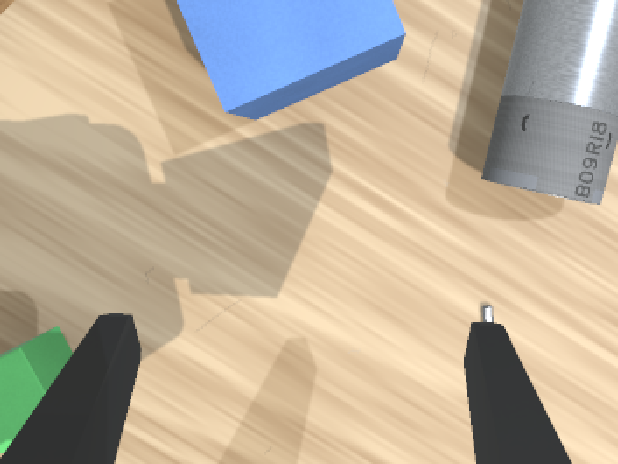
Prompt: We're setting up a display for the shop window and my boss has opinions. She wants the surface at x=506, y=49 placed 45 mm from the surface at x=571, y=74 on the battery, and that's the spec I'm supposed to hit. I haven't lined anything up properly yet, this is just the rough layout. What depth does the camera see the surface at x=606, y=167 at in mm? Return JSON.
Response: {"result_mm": 179}

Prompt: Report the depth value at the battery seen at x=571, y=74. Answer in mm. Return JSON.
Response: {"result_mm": 171}

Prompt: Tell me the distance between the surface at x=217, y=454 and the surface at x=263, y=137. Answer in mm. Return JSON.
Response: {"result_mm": 103}

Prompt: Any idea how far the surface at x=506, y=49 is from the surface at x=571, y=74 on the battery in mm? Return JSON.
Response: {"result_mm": 36}

